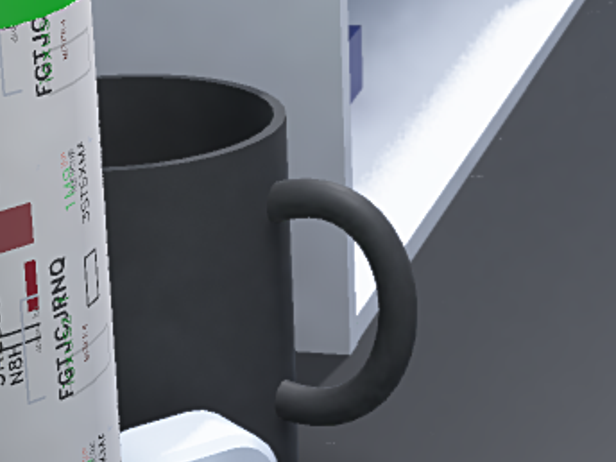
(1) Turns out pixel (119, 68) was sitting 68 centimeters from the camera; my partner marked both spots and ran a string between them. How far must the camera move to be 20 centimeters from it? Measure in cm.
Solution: That comes to 48 centimeters.
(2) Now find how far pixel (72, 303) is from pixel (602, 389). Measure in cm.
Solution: I get 24 centimeters.
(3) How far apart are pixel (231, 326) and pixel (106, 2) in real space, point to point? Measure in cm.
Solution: It comes to 14 centimeters.
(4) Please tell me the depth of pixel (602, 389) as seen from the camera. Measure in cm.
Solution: 66 centimeters from the camera.
